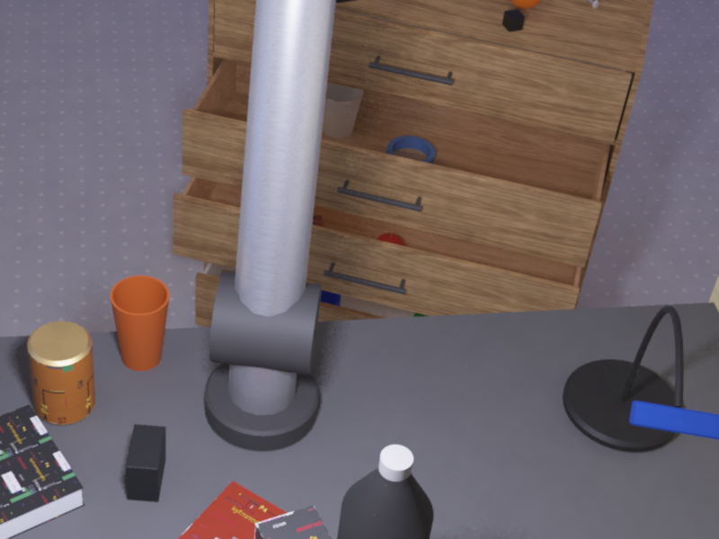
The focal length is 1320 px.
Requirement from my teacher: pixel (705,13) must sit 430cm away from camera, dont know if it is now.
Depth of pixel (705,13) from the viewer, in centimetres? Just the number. 415
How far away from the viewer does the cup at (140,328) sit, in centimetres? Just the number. 160
